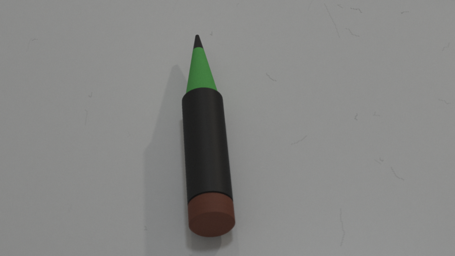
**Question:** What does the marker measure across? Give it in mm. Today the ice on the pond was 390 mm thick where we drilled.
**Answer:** The width of the marker is 17 mm.

